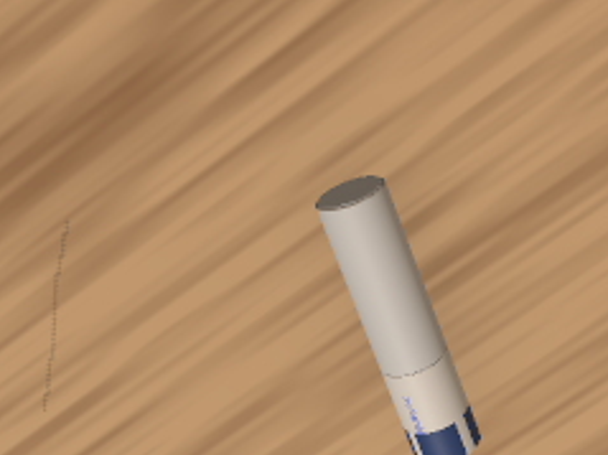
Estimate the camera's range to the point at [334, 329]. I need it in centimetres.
18.4 cm
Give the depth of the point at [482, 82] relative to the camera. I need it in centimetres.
16.8 cm
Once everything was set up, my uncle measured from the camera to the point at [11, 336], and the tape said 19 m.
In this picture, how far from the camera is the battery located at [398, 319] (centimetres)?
17.1 cm
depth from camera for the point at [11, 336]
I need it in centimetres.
That 19 m doesn't fit this picture. I'd estimate 18.9 cm.
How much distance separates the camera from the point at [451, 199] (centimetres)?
17.5 cm
